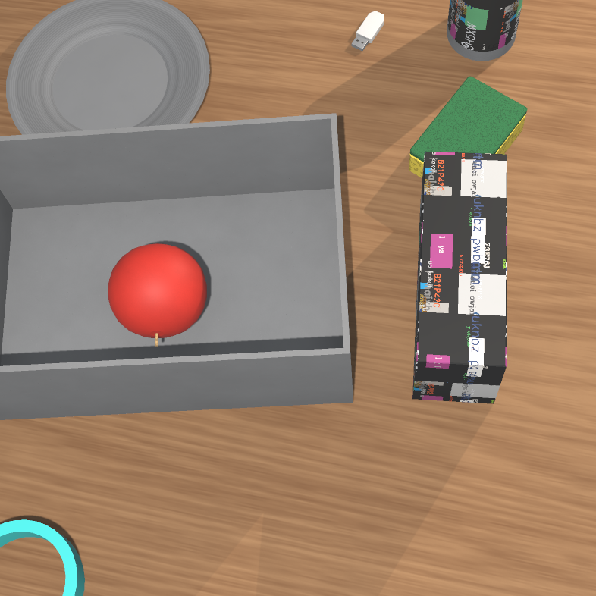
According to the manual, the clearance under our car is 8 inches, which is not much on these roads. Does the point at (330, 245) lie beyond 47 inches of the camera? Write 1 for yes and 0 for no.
0

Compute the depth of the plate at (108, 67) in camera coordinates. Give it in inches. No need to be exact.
41

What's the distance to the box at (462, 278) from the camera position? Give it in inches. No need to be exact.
33

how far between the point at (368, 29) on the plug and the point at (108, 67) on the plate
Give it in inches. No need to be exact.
10

